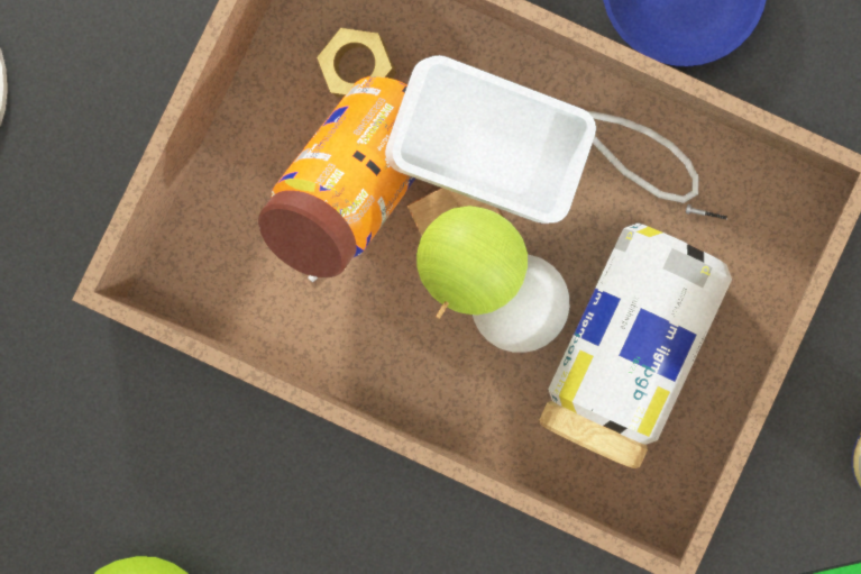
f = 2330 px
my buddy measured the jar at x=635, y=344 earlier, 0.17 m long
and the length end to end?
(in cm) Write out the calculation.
True span ≈ 17.0 cm (your figure)
Answer: 17.0 cm
